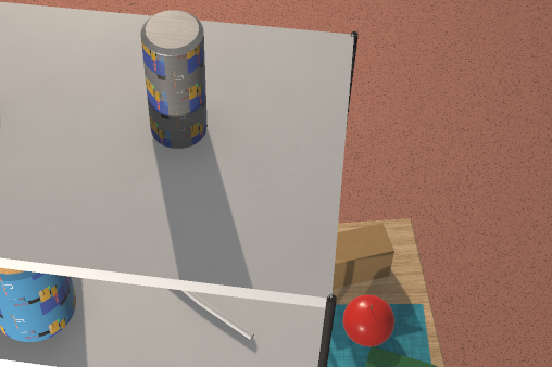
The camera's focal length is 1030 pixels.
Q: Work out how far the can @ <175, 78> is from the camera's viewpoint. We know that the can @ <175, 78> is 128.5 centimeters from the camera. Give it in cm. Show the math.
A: Depth ≈ 128.5 cm (from the question)
There's nothing to calculate: the depth is 128.5 cm.
